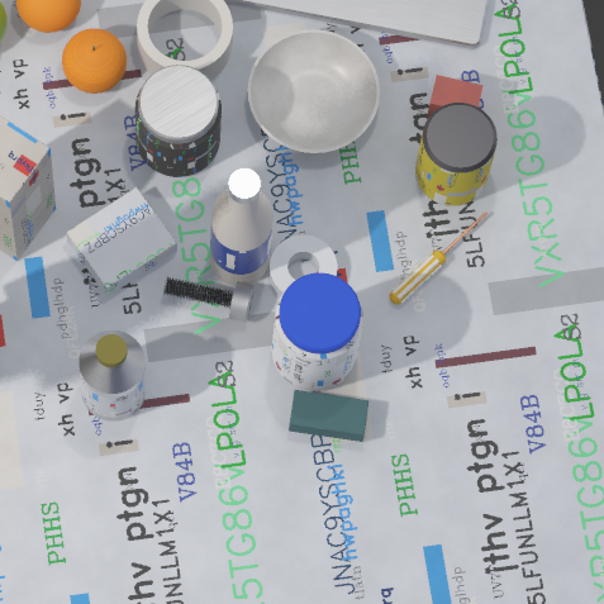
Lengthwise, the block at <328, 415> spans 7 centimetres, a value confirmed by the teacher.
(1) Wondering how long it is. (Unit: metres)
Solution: 0.07 m
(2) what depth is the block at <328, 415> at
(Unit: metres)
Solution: Approximately 3.21 m
